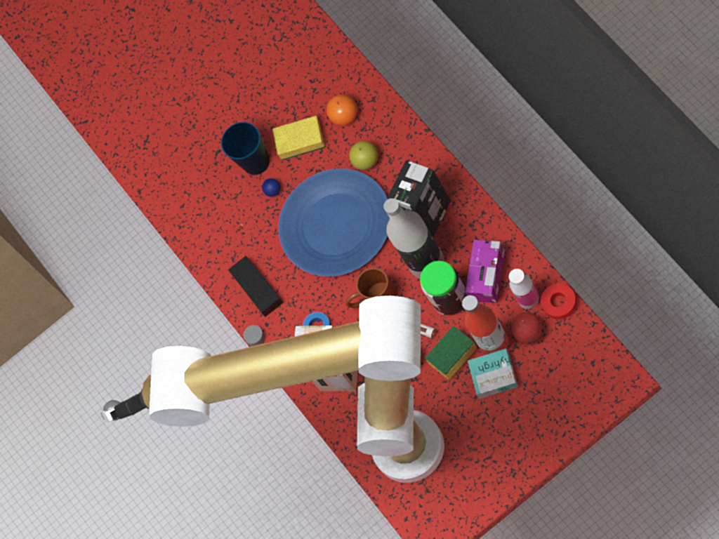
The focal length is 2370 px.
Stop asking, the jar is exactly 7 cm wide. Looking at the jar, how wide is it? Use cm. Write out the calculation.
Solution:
True span ~ 7.0 cm (your figure)
So the width is 7.0 cm.
